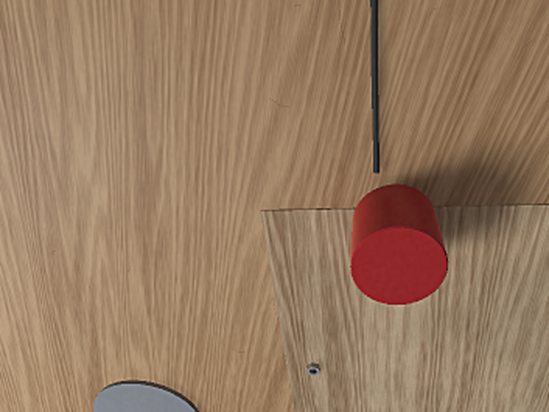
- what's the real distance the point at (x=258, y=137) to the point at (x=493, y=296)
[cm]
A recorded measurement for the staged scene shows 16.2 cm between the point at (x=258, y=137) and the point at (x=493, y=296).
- From what you told me, 16.2 cm.
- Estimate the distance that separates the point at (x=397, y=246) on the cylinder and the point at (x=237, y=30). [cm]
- I get 11.5 cm.
